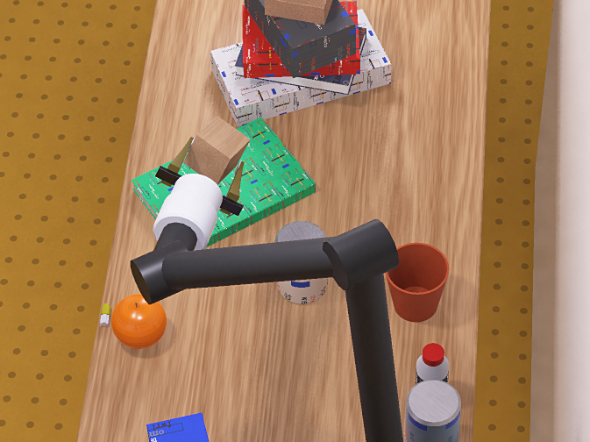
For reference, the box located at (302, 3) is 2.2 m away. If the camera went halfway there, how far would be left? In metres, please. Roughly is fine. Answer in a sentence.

That would be 1.1 m.

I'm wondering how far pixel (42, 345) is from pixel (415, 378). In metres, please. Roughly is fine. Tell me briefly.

Straight line: 1 m.

